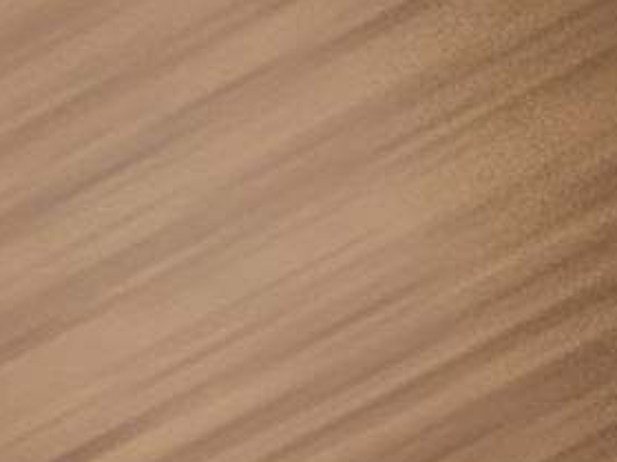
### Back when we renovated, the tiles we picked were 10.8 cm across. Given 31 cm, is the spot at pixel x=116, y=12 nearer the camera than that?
yep

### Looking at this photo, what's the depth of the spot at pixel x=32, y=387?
Somewhere near 23.5 cm.

